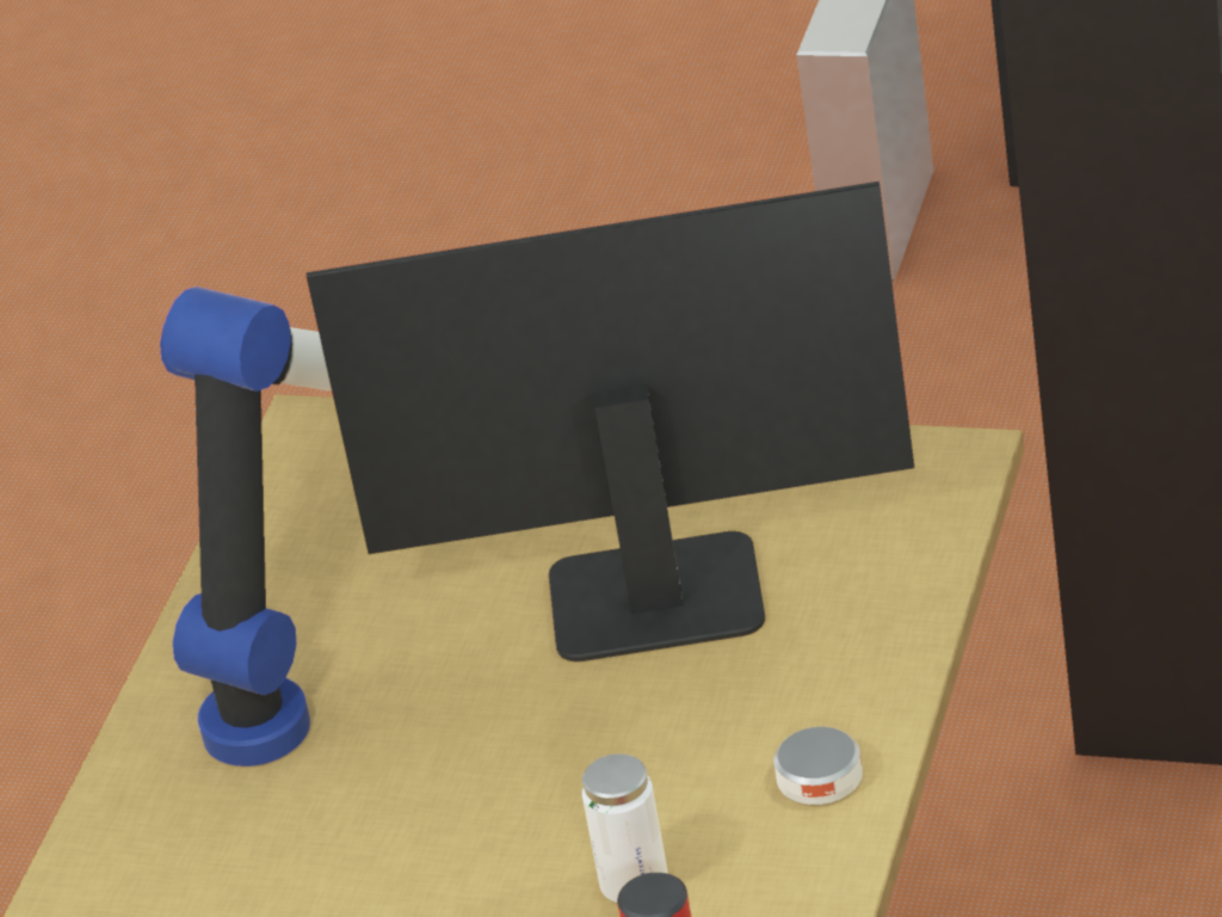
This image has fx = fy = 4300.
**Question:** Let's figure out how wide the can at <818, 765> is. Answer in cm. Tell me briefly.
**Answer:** Approximately 8 cm.

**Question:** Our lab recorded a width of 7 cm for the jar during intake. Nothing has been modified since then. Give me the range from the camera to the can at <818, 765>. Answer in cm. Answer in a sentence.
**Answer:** The depth is 448 cm.

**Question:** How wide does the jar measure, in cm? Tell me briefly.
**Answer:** According to the information above, 7 cm.

